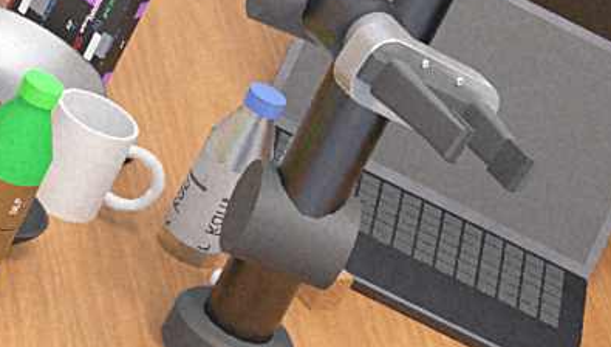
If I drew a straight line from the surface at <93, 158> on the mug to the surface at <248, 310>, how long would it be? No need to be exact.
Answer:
about 0.2 m
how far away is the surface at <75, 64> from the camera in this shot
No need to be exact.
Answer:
about 3.5 m
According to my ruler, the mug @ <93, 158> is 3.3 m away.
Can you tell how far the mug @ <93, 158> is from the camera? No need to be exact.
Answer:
3.3 m
